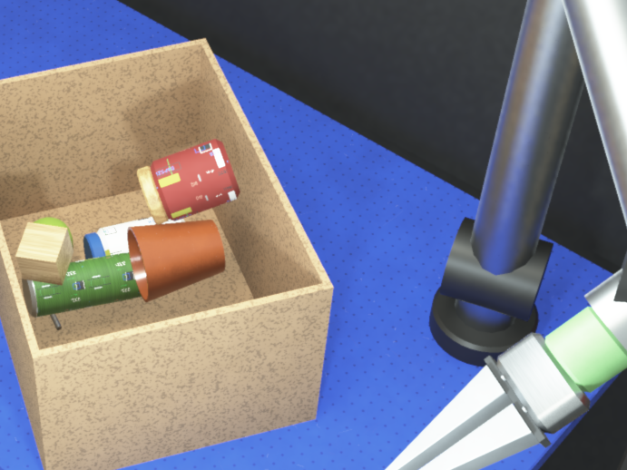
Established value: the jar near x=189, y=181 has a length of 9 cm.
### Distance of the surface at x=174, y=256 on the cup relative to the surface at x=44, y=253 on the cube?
13 cm

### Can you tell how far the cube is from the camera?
138 cm

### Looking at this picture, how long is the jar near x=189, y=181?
9 cm

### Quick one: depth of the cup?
137 cm

